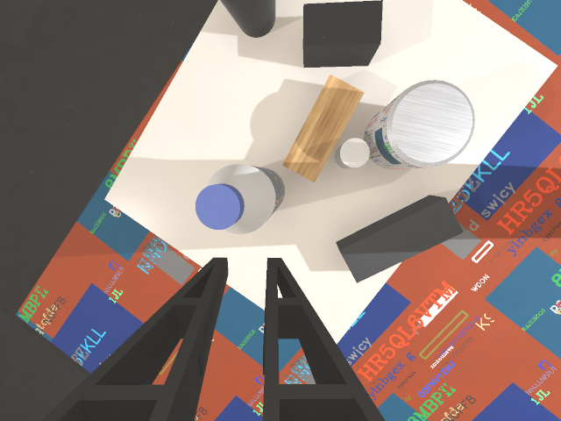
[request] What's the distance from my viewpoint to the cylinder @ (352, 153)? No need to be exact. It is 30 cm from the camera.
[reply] 30 cm
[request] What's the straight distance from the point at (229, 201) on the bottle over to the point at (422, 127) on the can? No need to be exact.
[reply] approx. 18 cm
